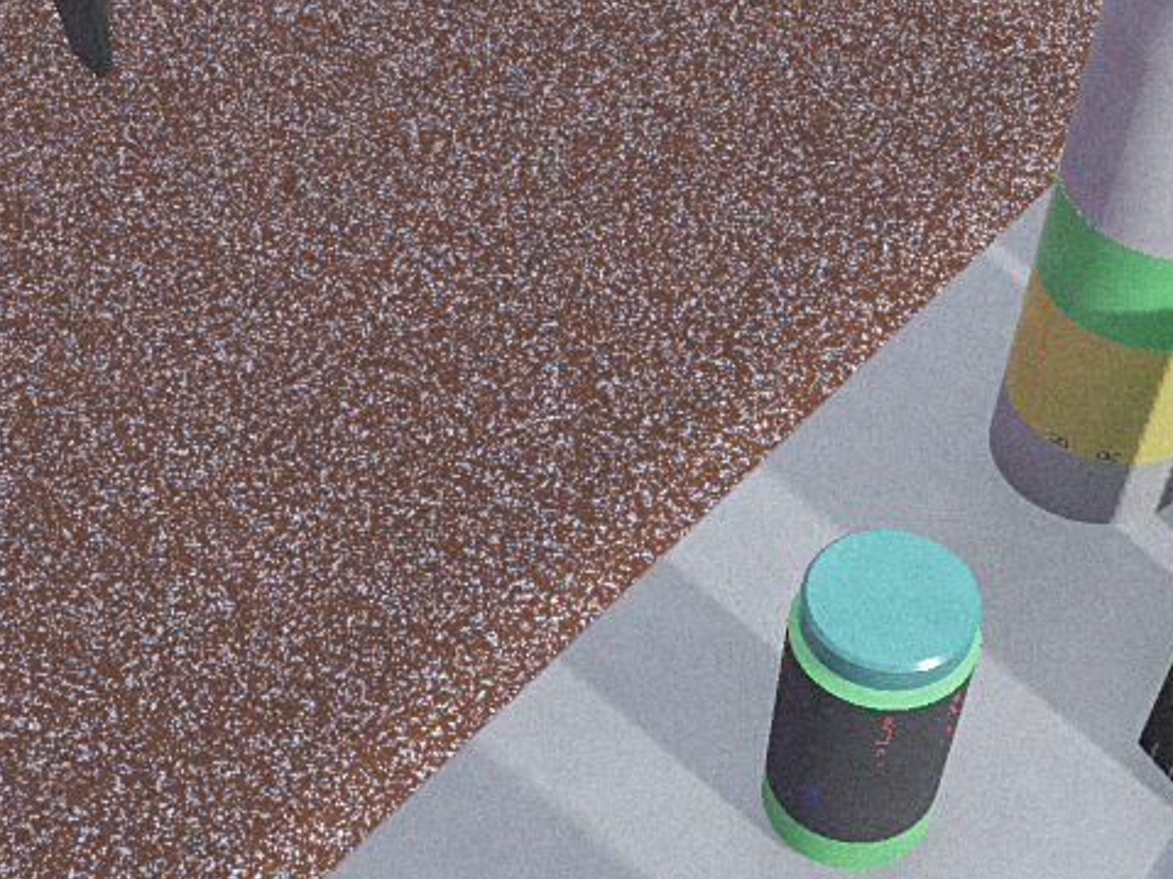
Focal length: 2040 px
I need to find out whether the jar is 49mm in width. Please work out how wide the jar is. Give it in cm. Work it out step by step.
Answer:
Depth ≈ 70.2 cm
Edge pixels: (780, 676), (956, 720)
Apparent size = √((956 − 780)² + (720 − 676)²) = 181 px
Physical size = depth × apparent size / focal length = 70.2 × 181 / 2040 = 6.2 cm
